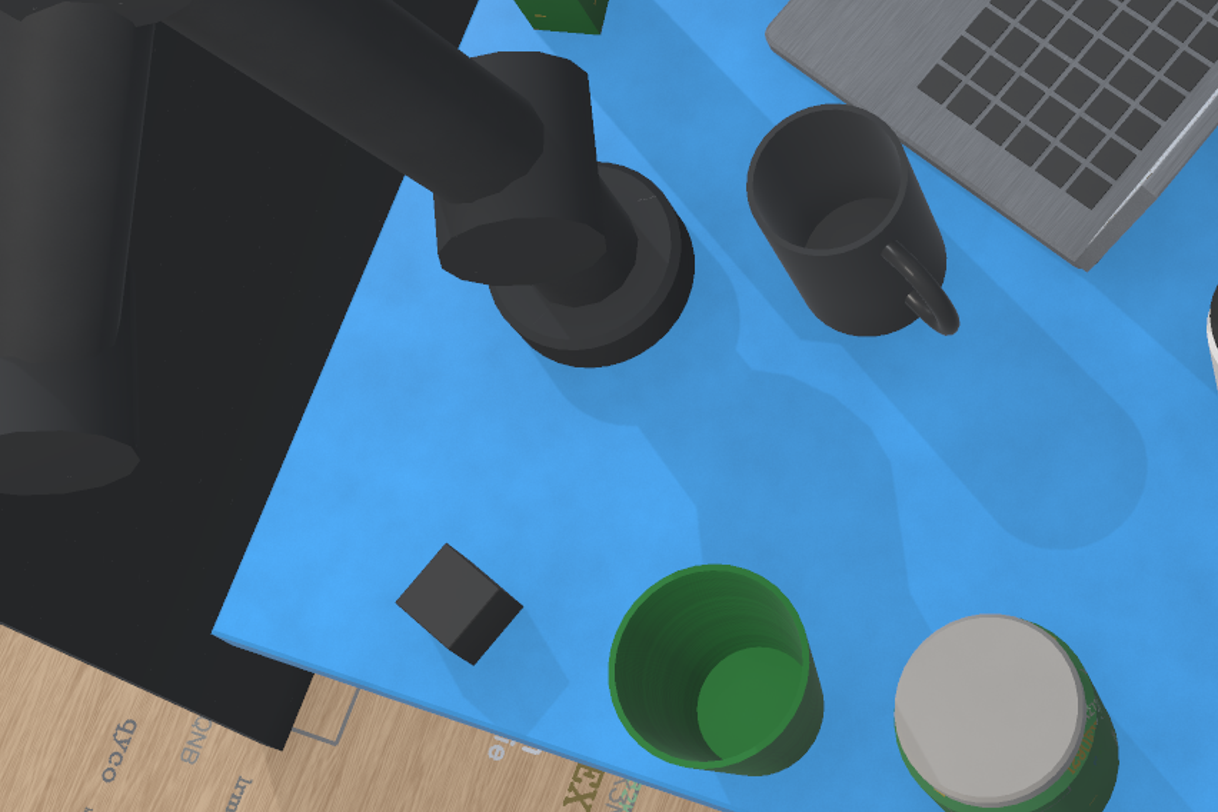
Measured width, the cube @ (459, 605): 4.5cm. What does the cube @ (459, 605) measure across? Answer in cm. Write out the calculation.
Real size ≈ 4.5 cm, as given
Answer: 4.5 cm
